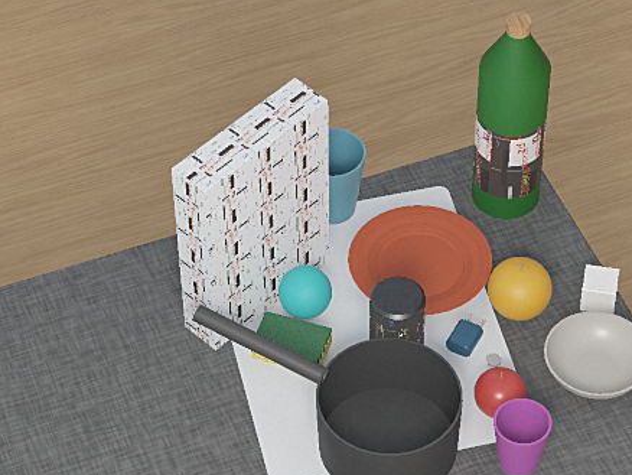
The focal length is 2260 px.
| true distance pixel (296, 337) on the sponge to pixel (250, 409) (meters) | 0.11 |
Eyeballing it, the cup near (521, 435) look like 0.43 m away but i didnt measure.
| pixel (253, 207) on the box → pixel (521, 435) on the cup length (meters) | 0.41 |
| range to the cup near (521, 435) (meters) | 2.66 |
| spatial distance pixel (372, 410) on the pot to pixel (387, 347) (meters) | 0.09 |
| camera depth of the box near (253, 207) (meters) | 2.66 |
